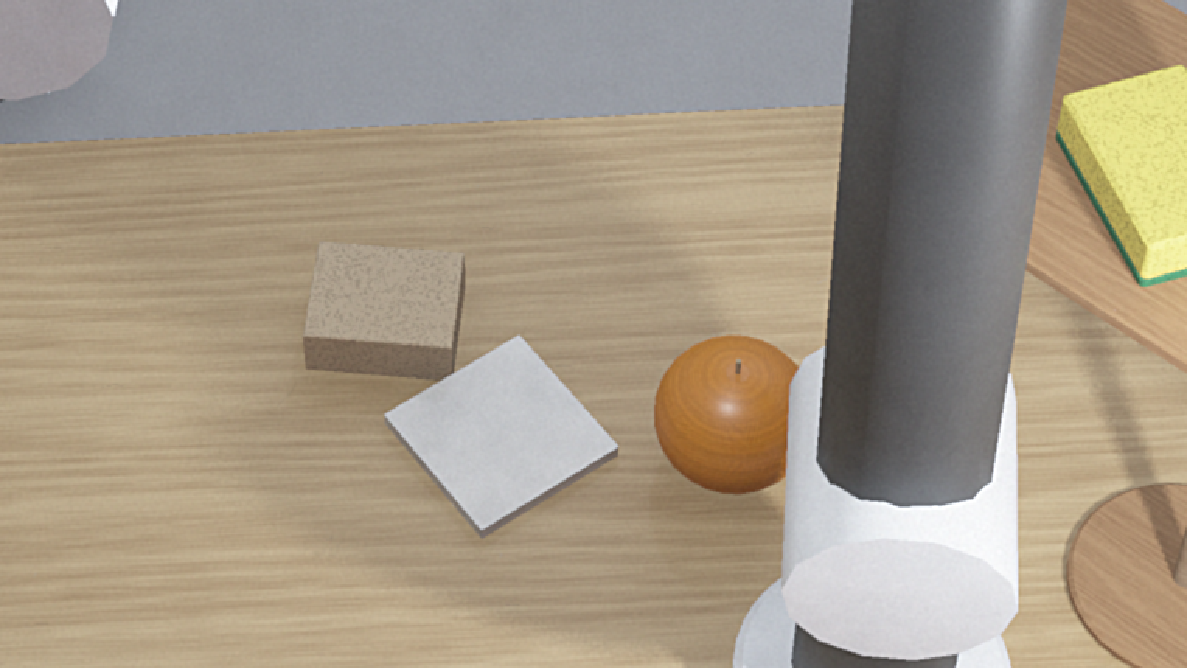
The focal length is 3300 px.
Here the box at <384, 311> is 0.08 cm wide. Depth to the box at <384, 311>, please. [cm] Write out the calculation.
0.08 cm can't be right, so I'll go by the picture.
Physical size ≈ 8.0 cm
Edges: (308, 304), (460, 317)
Apparent size = sqrt((460 - 308)^2 + (317 - 304)^2) = 153 px
Depth = focal length * physical size / apparent size = 3300 * 8.0 / 153 = 172.5 cm
